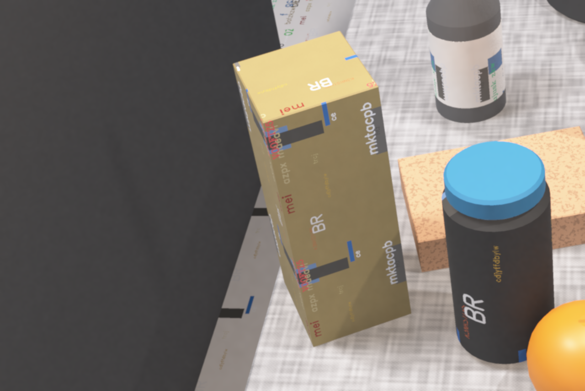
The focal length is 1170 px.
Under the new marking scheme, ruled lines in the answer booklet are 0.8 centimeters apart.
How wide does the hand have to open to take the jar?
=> 6.3 centimeters
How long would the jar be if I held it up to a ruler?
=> 14.5 centimeters
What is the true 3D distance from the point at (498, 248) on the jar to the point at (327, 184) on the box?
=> 11.1 centimeters
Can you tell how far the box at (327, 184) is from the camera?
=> 71.6 centimeters
